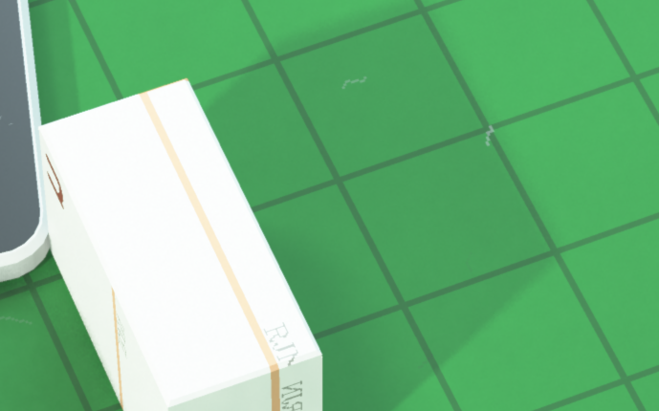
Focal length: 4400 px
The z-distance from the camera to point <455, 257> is 85 centimeters.
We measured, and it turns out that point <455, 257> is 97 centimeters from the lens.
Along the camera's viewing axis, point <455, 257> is 97 centimeters out.
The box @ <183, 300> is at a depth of 91 centimeters.
